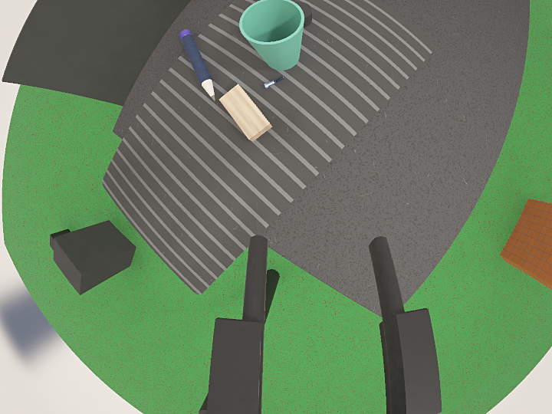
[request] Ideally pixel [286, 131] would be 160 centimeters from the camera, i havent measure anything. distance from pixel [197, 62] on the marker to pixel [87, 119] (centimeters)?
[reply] 190.8 centimeters
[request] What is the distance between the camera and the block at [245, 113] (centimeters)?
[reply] 25.8 centimeters
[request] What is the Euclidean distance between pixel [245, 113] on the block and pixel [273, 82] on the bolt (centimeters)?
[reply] 5.6 centimeters
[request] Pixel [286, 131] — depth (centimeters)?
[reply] 27.3 centimeters
